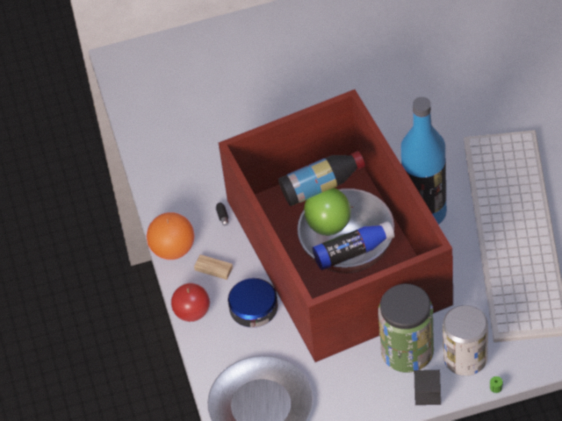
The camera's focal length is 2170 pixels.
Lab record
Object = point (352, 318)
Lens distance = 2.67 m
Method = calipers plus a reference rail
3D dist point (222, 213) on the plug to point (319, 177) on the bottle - 0.17 m
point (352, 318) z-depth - 2.67 m
